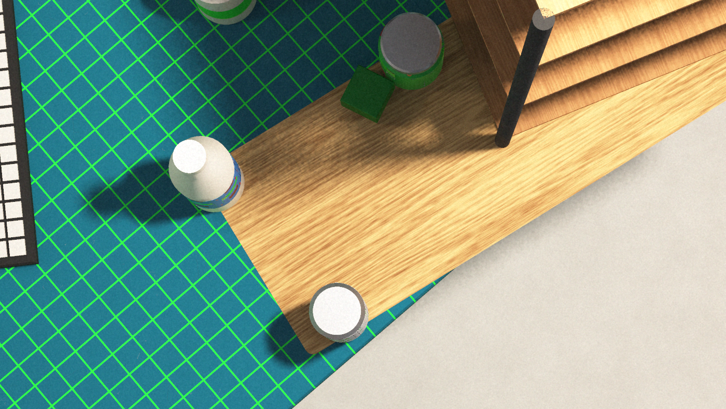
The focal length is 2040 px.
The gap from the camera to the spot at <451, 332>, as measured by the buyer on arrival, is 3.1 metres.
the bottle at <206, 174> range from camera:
2 metres
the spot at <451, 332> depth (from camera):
3.1 metres
